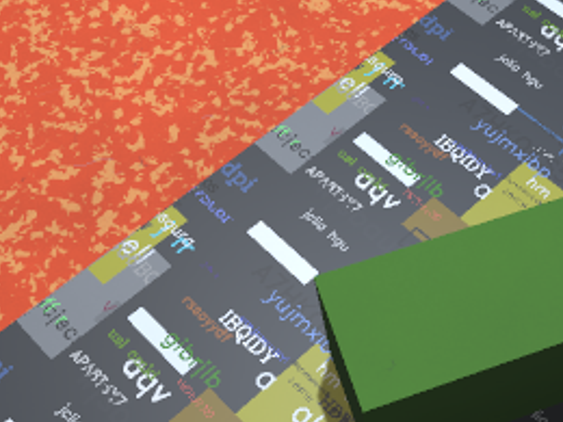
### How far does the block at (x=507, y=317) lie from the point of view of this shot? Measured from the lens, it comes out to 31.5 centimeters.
It's 31.5 centimeters away.

